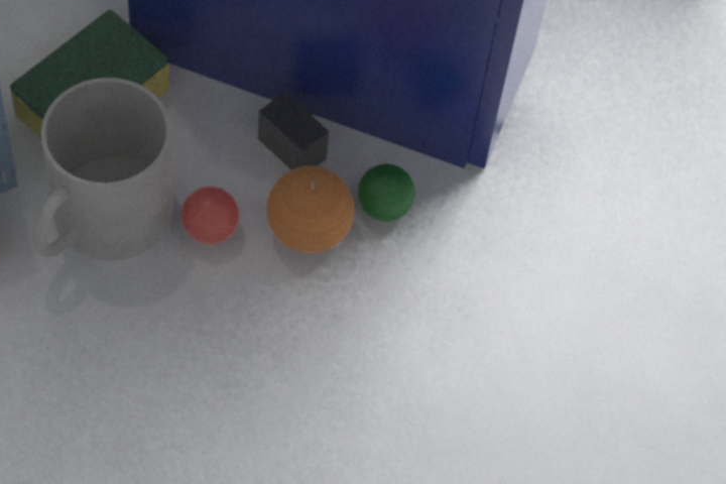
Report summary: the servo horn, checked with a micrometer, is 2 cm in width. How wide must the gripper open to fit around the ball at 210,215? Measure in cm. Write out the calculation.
Depth ~ 133.5 cm
Endpoints: (182, 214), (238, 214)
Apparent span = 238 - 182 = 56 px
Focal length ~ 1850 px
True span = depth * apparent span / focal length = 133.5 * 56 / 1850 = 4.0 cm
